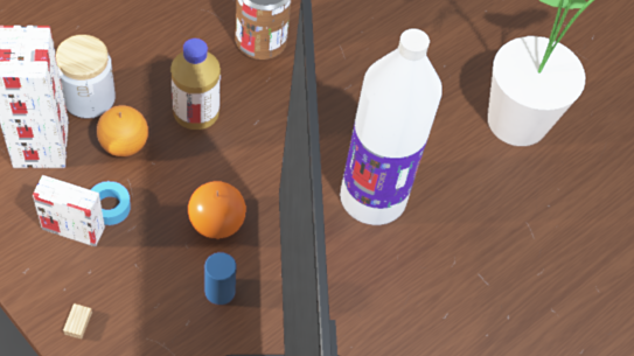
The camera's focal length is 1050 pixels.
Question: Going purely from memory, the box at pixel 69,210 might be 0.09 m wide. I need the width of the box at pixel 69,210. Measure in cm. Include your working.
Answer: Distance from the camera ≈ 128.6 cm
Edges: (34, 199), (102, 221)
Size in pixels = √((102 - 34)² + (221 - 199)²) = 71 px
Physical size = distance from the camera · size in pixels / focal length = 128.6 · 71 / 1050 = 8.7 cm
